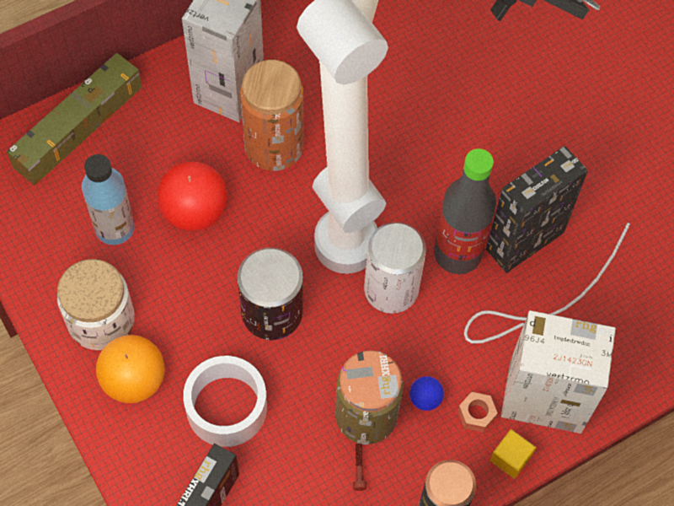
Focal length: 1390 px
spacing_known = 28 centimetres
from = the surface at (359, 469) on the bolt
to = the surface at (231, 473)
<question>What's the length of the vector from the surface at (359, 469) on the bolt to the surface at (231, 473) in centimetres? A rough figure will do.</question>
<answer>28 centimetres.</answer>
